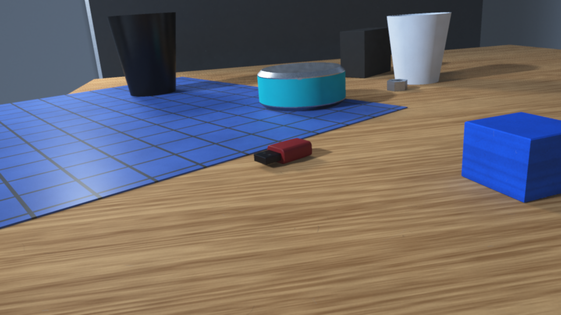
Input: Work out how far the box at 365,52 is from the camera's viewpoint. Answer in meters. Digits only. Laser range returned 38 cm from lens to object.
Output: 0.38
